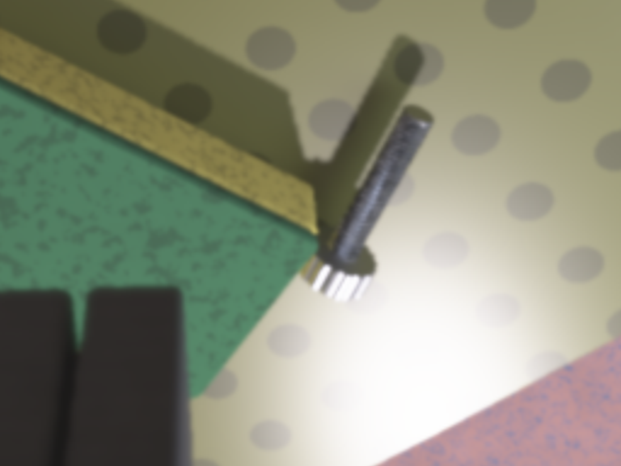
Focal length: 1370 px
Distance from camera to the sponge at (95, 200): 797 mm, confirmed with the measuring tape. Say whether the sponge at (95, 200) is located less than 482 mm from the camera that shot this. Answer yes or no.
No.
